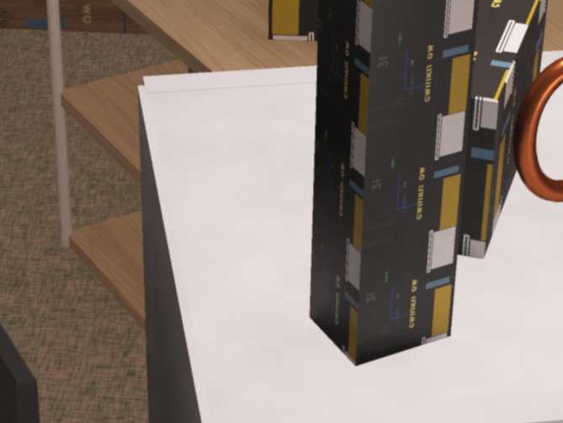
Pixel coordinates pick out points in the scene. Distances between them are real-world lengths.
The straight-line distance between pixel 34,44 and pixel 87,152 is 24.2 centimetres.
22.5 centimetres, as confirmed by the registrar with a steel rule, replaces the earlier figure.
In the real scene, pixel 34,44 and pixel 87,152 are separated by 22.5 centimetres, point to point.
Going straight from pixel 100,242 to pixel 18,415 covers 88.7 centimetres.
